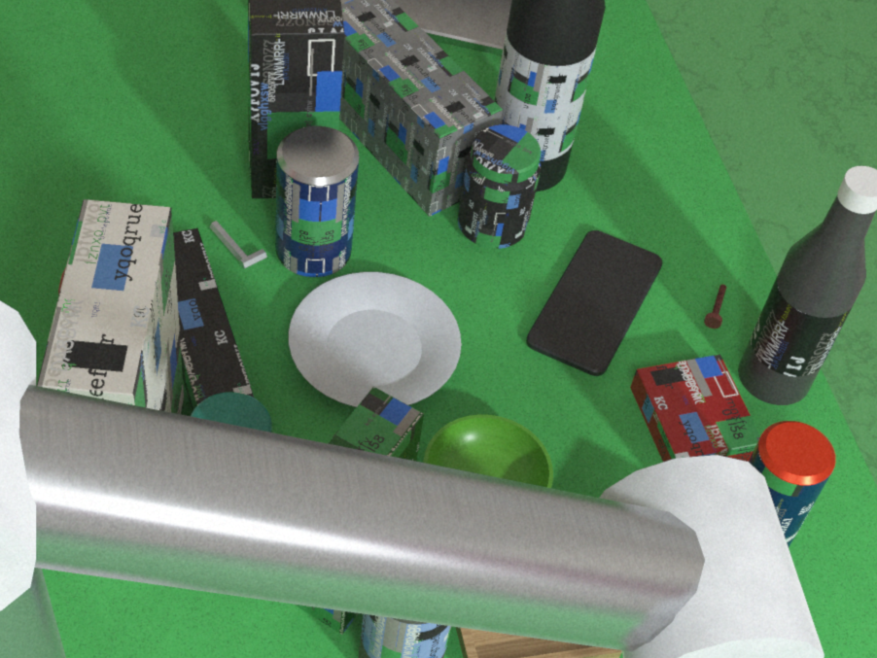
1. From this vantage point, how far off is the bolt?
Around 125.4 cm
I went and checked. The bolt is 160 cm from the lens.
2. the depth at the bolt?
160 cm
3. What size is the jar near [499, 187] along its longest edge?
Around 13.5 cm
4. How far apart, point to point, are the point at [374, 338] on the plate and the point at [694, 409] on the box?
Around 33.6 cm
